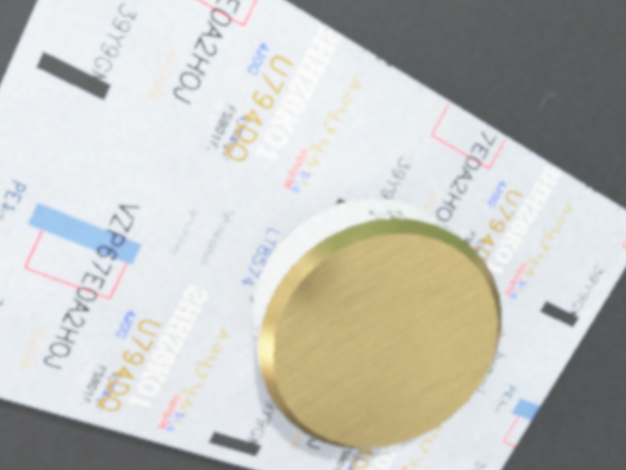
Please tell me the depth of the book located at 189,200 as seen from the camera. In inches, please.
8 inches
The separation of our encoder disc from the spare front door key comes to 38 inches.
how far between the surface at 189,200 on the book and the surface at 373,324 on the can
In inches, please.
2.9 inches
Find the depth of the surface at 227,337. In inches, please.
8.6 inches
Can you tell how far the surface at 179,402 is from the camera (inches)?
8.8 inches
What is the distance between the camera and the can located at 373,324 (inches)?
7.4 inches
